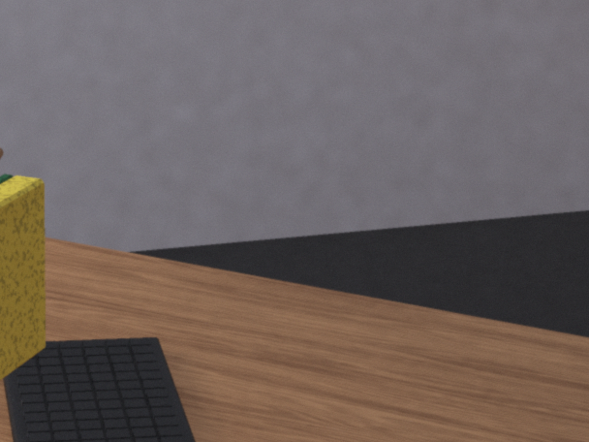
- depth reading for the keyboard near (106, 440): 1.61 metres
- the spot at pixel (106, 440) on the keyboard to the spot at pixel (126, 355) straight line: 0.17 metres
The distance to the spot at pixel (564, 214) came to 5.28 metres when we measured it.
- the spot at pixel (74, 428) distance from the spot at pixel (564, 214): 3.75 metres
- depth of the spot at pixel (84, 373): 1.73 metres
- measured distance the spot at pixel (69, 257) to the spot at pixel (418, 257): 2.92 metres
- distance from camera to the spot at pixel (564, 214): 5.28 metres
